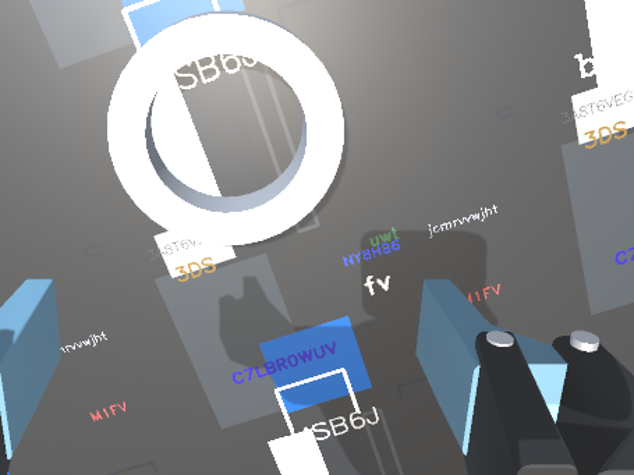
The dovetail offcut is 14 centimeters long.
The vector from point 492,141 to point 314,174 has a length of 10 centimeters.
